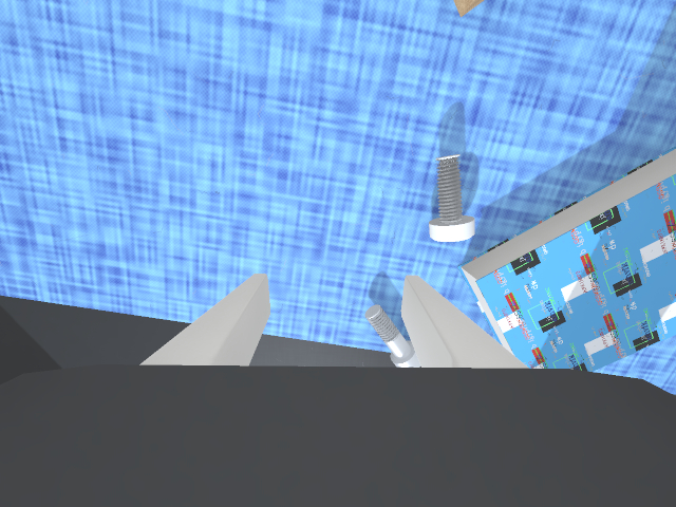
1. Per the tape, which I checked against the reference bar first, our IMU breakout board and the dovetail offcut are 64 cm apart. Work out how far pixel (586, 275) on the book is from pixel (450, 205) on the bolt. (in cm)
10.9 cm
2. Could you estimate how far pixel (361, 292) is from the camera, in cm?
22.4 cm
